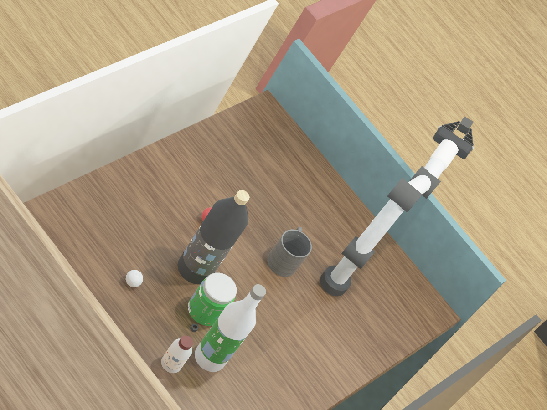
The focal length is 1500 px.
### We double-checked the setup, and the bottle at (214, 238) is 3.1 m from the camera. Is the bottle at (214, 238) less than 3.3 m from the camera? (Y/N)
Y

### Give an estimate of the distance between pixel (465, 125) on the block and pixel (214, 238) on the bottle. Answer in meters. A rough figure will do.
0.7 m

